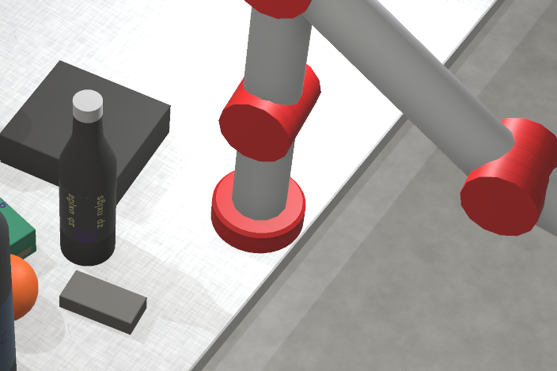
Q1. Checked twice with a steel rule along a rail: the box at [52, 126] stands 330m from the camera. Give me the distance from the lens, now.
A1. That 330m doesn't fit this picture. I'd estimate 1.91m.

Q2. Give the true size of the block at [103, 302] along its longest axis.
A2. 0.09m

